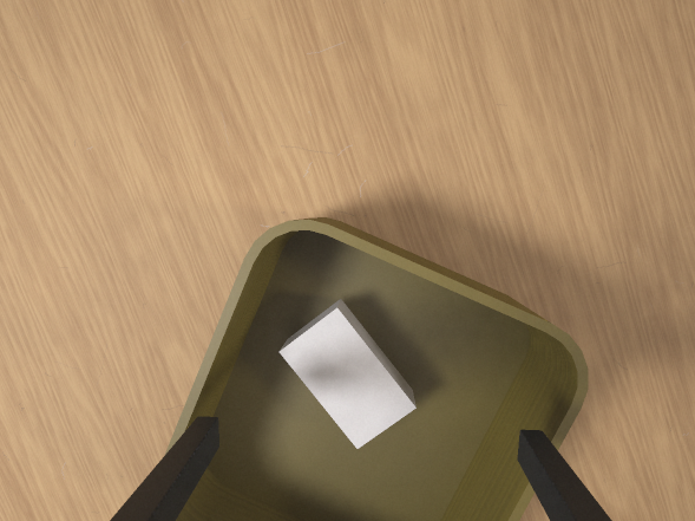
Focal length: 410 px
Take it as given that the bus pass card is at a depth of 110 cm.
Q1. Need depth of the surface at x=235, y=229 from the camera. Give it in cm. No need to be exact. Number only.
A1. 19

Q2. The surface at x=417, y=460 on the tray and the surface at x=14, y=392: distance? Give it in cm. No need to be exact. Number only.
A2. 20

